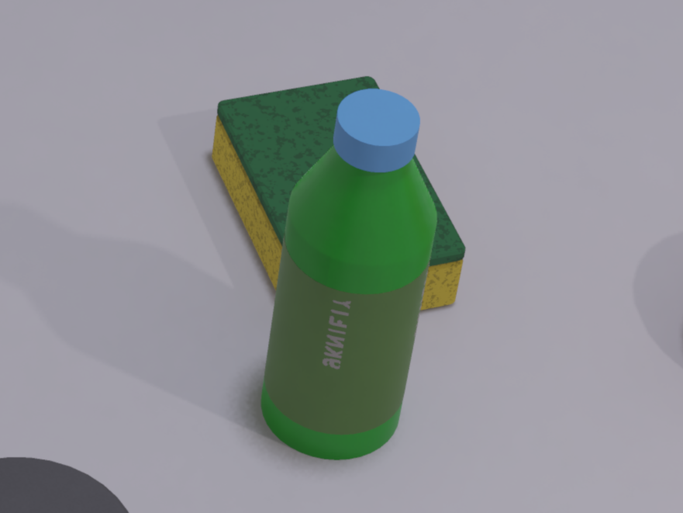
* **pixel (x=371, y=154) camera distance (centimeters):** 110.9
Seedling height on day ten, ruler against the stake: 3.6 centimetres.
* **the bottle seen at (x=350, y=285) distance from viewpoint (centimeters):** 113.8
